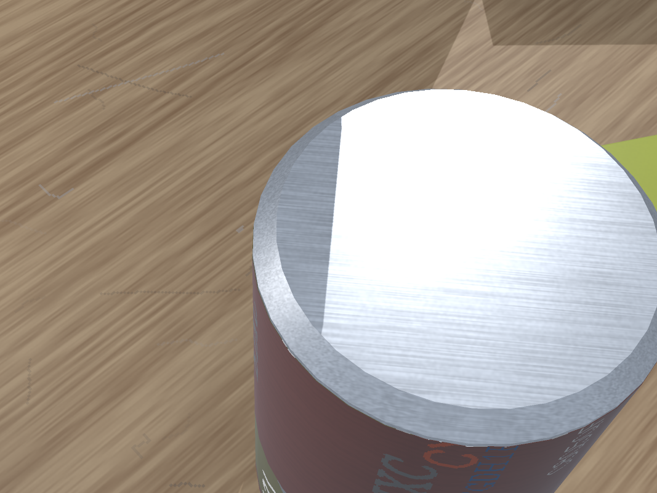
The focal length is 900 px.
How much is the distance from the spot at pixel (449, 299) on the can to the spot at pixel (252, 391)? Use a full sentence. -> The Euclidean distance from the spot at pixel (449, 299) on the can to the spot at pixel (252, 391) measures 4.7 inches.
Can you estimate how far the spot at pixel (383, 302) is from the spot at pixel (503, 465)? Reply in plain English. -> Straight-line distance, the spot at pixel (503, 465) to the spot at pixel (383, 302): 1.3 inches.
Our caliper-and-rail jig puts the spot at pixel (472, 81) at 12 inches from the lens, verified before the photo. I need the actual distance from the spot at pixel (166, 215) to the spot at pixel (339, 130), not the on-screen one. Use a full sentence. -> The straight-line distance between the spot at pixel (166, 215) and the spot at pixel (339, 130) is 4.9 inches.
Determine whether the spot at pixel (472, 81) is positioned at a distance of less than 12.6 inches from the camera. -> Yes
